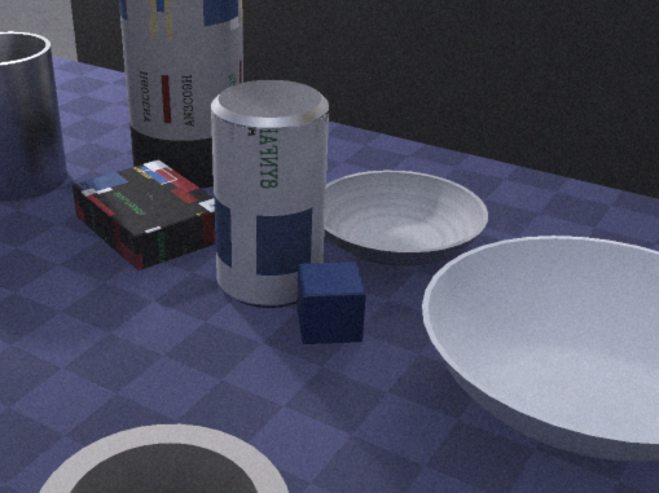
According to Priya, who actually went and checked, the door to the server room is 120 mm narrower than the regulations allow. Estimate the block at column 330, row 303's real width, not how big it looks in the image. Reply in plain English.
The width across the block at column 330, row 303 works out to 36 mm.
